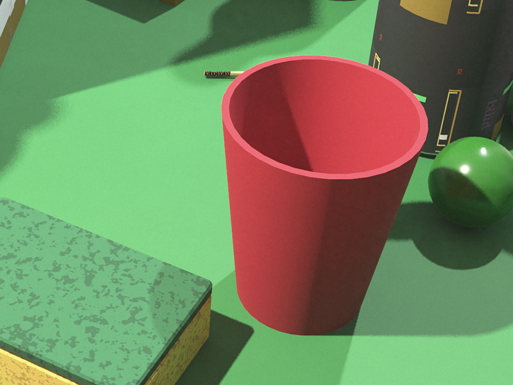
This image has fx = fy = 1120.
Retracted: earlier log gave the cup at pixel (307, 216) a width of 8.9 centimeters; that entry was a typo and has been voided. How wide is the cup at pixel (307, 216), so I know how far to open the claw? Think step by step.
Depth ≈ 43.8 cm
Opposite edges: (229, 202), (407, 186)
Size in pixels = sqrt((407 - 229)^2 + (202 - 186)^2) = 179 px
Physical size = depth * size in pixels / focal length = 43.8 * 179 / 1120 = 7.0 cm
